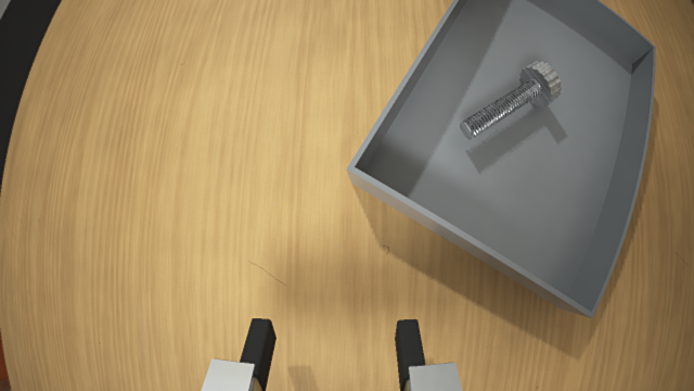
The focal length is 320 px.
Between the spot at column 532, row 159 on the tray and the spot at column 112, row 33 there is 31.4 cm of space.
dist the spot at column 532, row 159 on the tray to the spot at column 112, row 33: 31.4 cm
